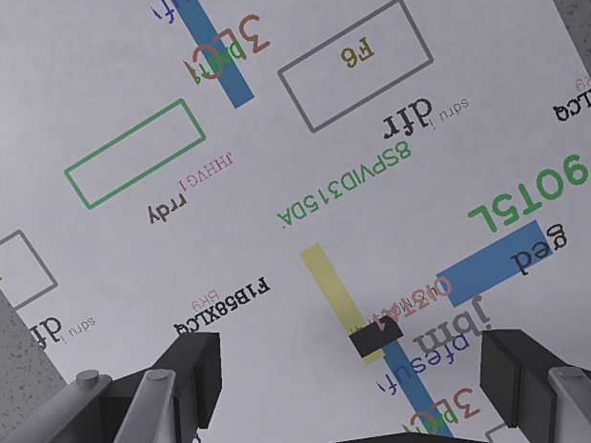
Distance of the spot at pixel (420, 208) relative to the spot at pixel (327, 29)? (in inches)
It comes to 2.6 inches.
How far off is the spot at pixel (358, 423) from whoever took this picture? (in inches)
Depth: 7.1 inches.
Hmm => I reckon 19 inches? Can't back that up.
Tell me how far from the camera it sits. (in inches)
About 7.1 inches from the camera.
